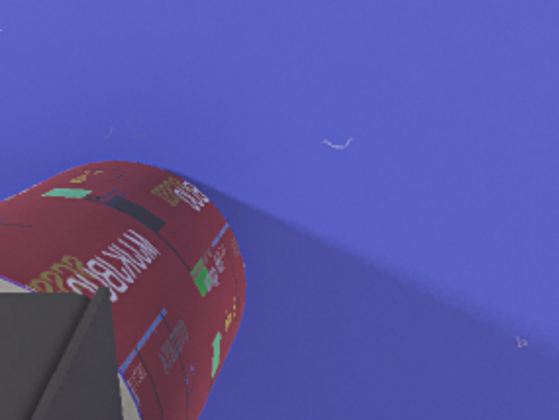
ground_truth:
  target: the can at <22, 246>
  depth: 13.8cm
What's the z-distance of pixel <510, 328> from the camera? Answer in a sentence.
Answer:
Pixel <510, 328> has a depth from the camera of 21.4cm.
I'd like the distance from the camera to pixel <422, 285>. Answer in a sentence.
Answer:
Pixel <422, 285> is at a depth of 21.4cm.
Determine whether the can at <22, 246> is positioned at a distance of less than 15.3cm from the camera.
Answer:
Yes.
